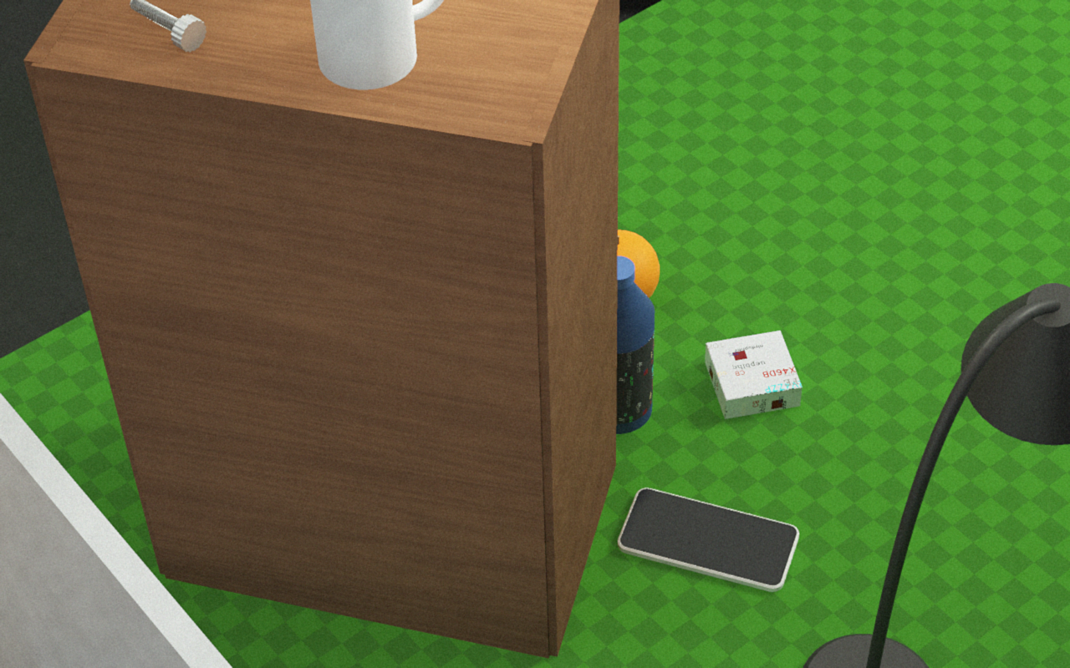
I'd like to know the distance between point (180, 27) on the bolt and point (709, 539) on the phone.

0.72m

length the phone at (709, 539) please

0.15m

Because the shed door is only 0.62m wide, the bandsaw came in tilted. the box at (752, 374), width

0.08m

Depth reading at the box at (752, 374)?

1.99m

